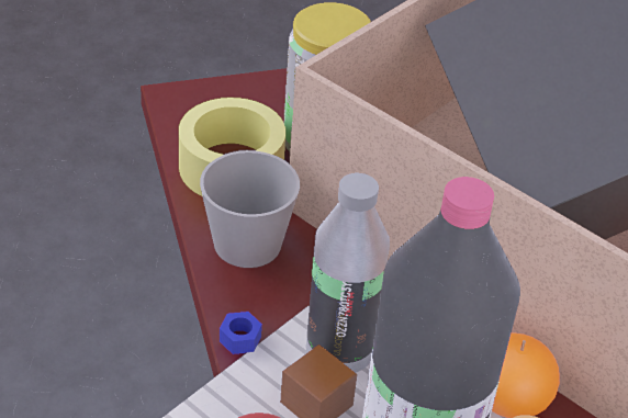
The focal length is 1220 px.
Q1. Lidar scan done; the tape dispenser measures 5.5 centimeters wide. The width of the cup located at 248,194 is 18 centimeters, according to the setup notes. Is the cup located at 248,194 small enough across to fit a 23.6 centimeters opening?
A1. Yep.

